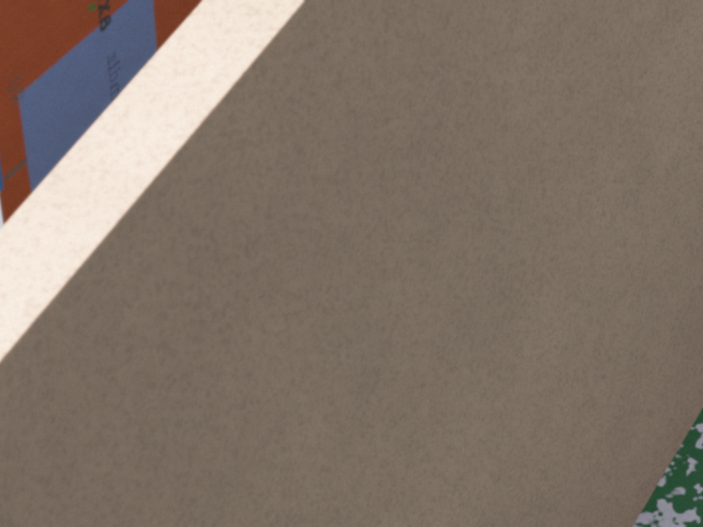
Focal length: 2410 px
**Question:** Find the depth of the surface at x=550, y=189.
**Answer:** Approximately 44.4 centimeters.

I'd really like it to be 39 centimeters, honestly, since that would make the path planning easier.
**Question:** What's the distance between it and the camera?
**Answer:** Approximately 44.4 centimeters.

